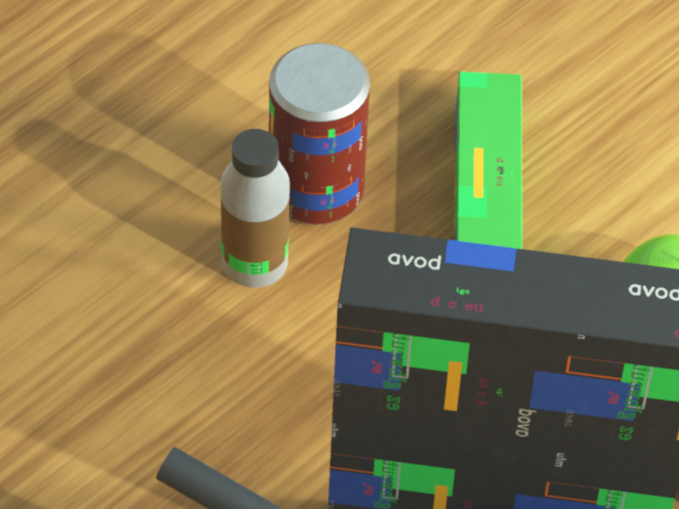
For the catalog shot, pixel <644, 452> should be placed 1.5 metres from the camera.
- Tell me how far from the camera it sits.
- 1.57 metres from the camera.
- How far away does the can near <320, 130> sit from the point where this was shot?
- 1.8 metres.
